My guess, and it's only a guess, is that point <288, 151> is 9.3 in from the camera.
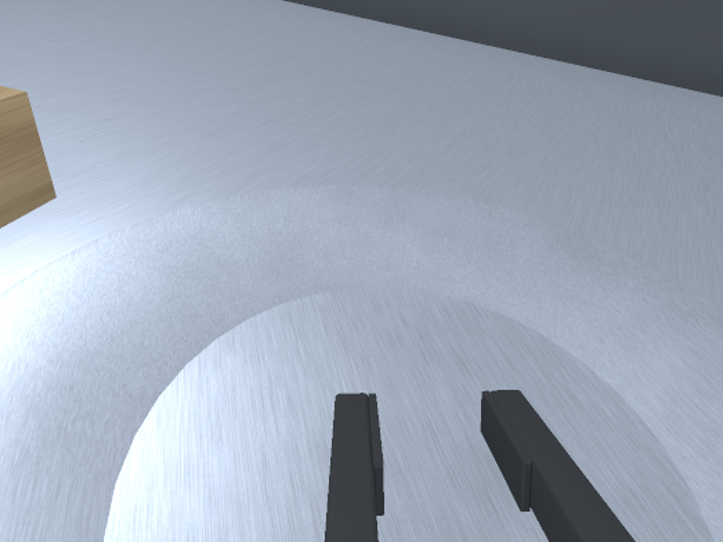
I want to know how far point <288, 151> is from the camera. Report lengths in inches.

10.5

